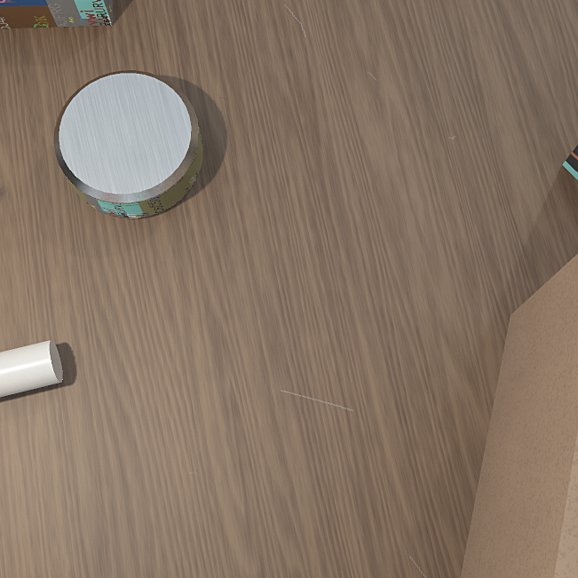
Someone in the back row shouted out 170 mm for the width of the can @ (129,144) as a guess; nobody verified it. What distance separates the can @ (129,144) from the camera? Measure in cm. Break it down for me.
Actual span ≈ 8.3 cm
Edge pixels: (60, 167), (197, 121)
Apparent span = √((197 - 60)² + (167 - 121)²) = 145 px
Focal length ≈ 880 px
Depth = focal length · actual span / apparent span = 880 · 8.3 / 145 = 50.4 cm
